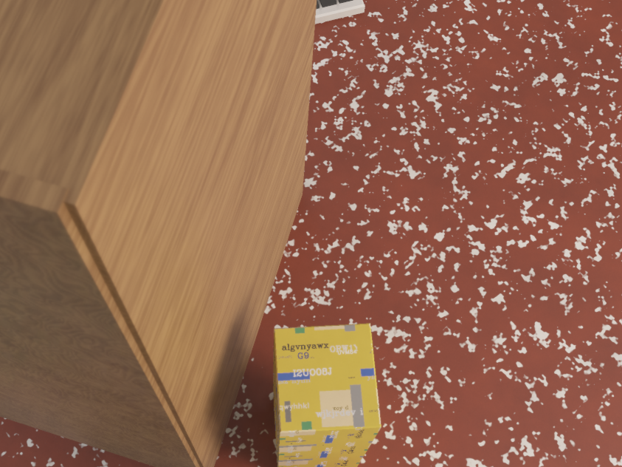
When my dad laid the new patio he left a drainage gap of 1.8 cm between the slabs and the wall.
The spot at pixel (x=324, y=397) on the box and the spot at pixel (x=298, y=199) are 29.4 cm apart.
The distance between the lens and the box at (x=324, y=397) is 57.5 cm.
